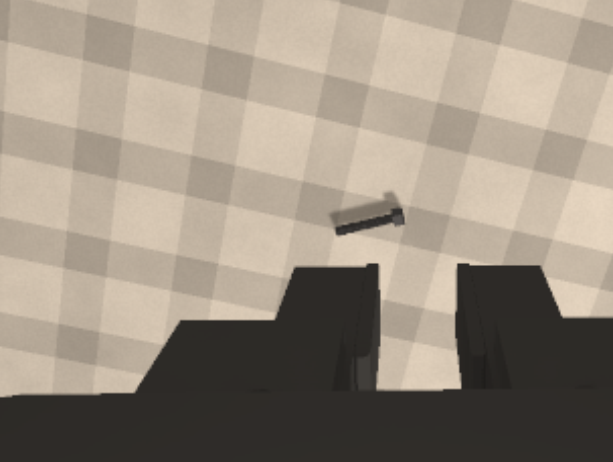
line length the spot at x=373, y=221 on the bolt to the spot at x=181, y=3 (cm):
7.6
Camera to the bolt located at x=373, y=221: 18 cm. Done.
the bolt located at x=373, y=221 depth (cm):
18
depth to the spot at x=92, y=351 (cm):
21.6
